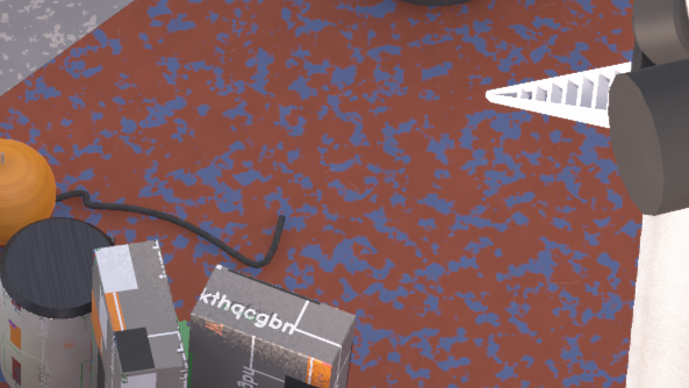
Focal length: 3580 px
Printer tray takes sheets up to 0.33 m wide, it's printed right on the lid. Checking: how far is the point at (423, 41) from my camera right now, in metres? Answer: approximately 2.41 m
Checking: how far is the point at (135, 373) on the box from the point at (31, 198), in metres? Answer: approximately 0.25 m
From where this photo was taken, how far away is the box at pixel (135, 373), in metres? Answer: approximately 2.03 m
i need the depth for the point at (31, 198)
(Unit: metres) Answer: approximately 2.25 m
